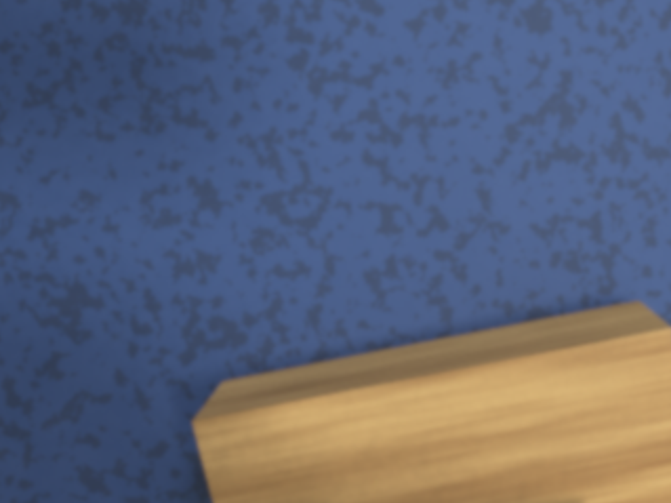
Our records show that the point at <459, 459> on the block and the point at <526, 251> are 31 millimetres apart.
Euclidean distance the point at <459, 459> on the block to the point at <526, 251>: 31 millimetres
